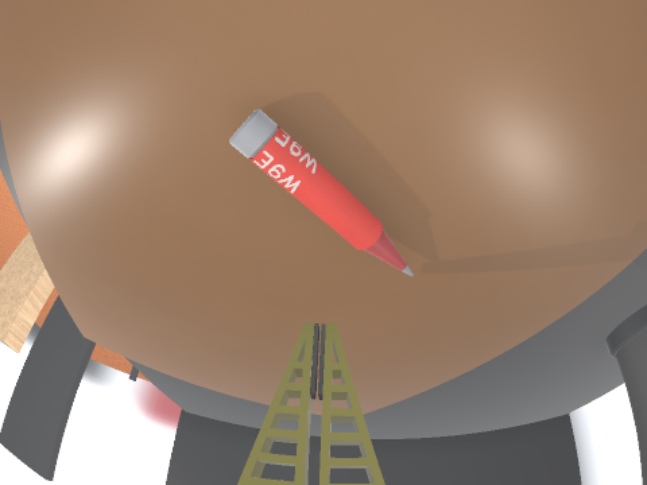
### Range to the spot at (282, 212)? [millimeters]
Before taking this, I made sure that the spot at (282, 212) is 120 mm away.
Depth: 120 mm.

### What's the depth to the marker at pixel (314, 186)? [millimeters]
It's 94 mm away.

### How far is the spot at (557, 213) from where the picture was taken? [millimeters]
The depth is 105 mm.

